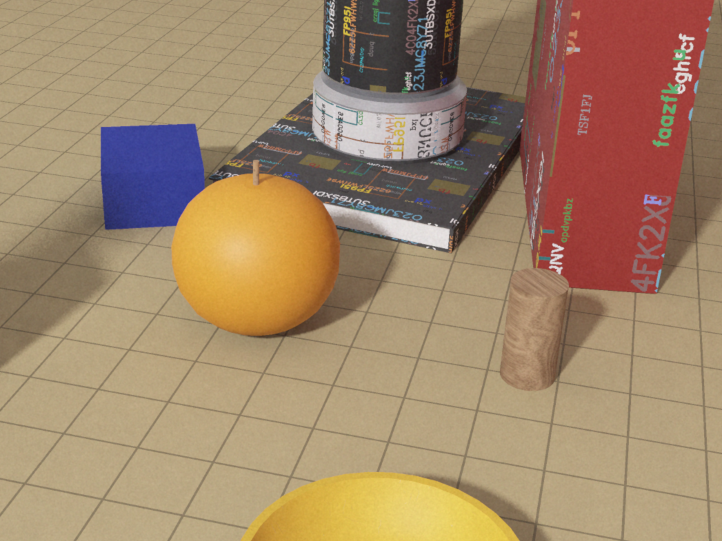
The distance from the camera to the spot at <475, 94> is 69.8 centimetres.
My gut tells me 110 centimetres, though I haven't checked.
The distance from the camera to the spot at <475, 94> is 69.8 centimetres.
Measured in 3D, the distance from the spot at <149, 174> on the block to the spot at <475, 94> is 24.3 centimetres.
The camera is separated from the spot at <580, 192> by 49.5 centimetres.
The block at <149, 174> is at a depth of 54.1 centimetres.
